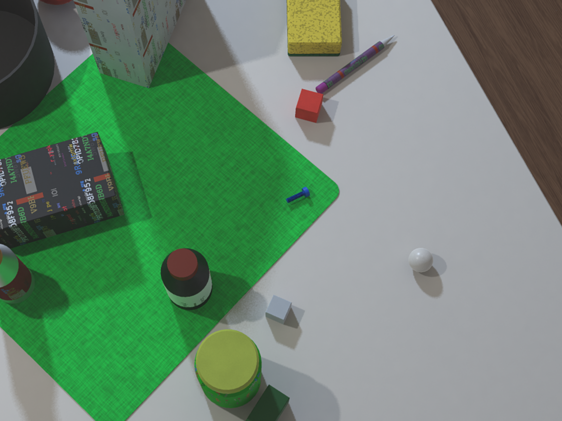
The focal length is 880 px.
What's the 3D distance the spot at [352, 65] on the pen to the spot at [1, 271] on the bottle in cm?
About 47 cm apart.

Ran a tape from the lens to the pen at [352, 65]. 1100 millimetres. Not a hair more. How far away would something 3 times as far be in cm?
Going by the figure you gave, it's 330 cm.

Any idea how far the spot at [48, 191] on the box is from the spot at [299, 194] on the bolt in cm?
28.7 cm

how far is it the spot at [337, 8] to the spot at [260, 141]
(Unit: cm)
It comes to 19.6 cm.

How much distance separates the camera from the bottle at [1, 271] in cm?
The depth is 91.2 cm.

